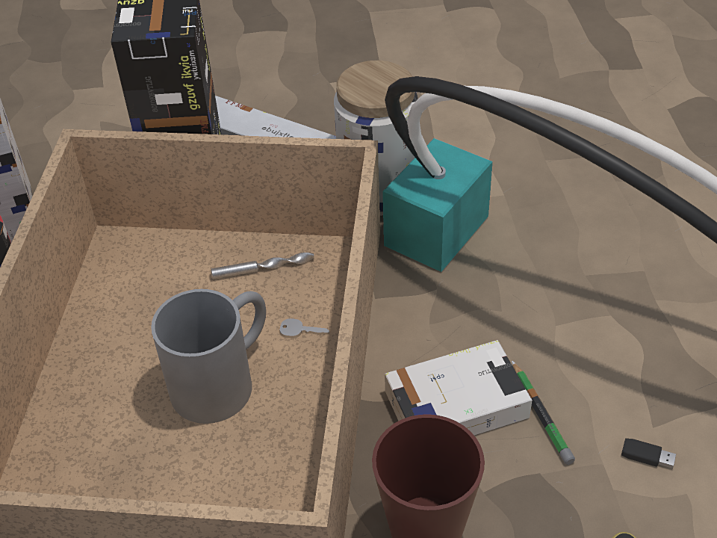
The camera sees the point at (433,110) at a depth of 119.5 cm.
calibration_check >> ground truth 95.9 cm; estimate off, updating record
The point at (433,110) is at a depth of 95.9 cm.
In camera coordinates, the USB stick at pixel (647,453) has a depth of 69.3 cm.
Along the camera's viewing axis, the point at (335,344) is 77.1 cm out.
